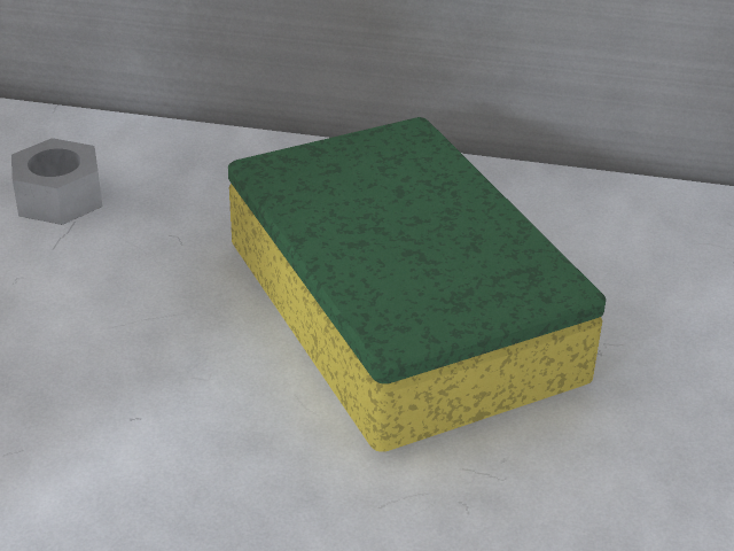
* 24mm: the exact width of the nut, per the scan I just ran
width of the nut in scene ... 24mm
